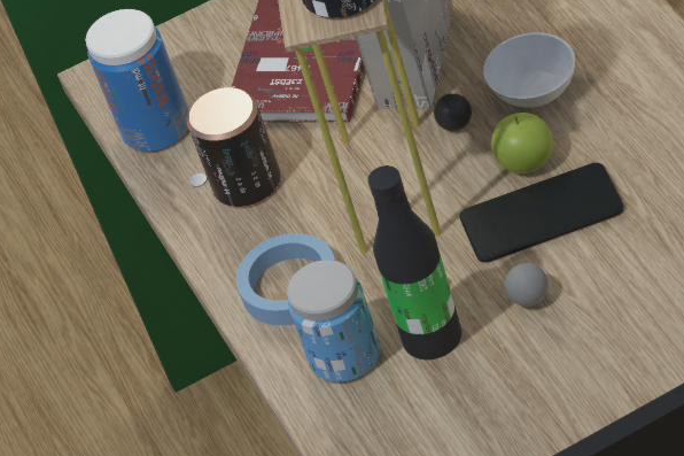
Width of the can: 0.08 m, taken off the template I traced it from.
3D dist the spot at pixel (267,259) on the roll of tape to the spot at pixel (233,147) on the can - 0.13 m.
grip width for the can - 0.08 m.
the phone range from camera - 2.76 m.
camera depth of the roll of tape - 2.76 m.
